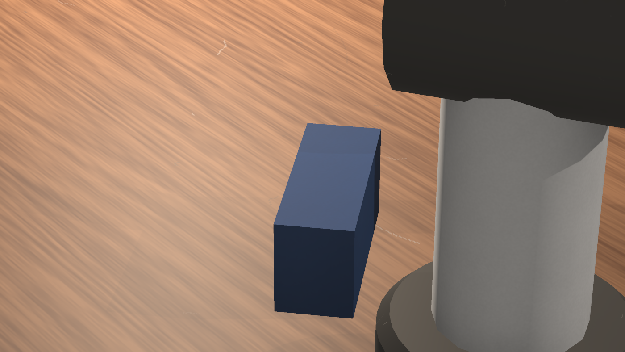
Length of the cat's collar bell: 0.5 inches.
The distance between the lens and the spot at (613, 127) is 27.2 inches.
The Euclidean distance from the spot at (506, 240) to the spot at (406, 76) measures 2.2 inches.
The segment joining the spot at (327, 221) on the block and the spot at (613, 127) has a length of 6.8 inches.
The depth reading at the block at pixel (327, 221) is 22.3 inches.
